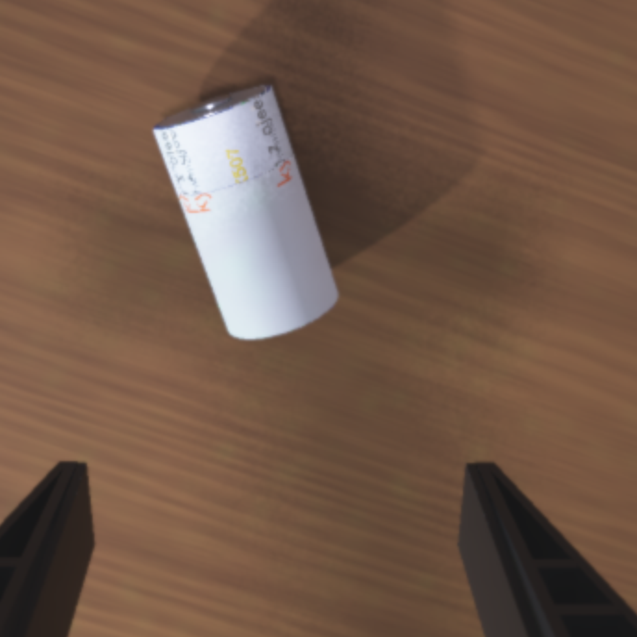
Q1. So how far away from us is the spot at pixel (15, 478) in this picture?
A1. 290 mm

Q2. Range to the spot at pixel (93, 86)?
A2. 244 mm

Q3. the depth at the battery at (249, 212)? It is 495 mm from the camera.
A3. 495 mm

